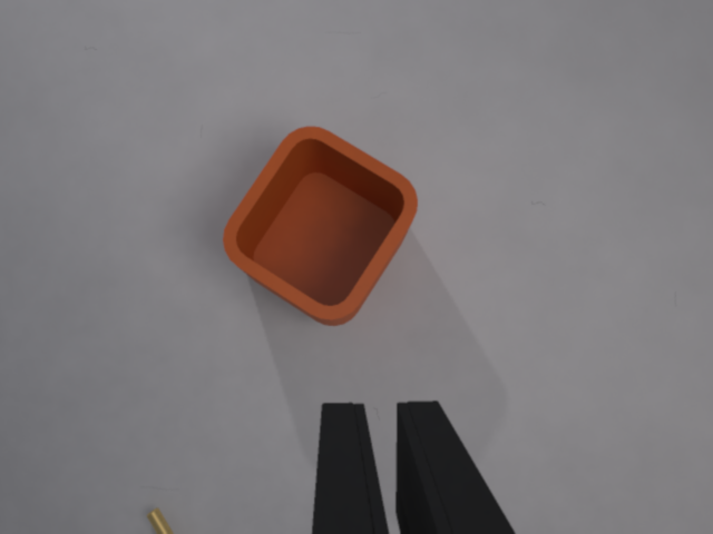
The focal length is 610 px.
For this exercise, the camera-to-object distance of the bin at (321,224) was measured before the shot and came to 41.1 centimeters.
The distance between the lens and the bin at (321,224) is 41.1 centimeters.
